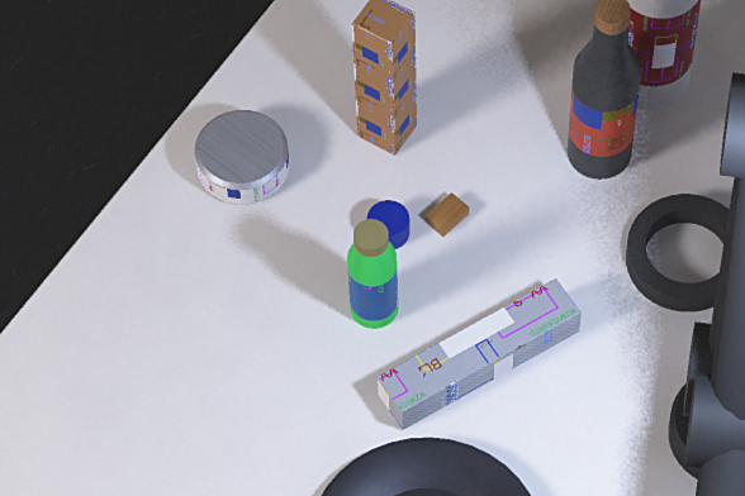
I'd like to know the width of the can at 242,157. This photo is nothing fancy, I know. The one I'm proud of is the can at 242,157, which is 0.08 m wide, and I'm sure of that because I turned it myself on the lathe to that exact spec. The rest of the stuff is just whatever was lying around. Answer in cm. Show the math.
Real size ≈ 8.0 cm, as given
So the width is 8.0 cm.
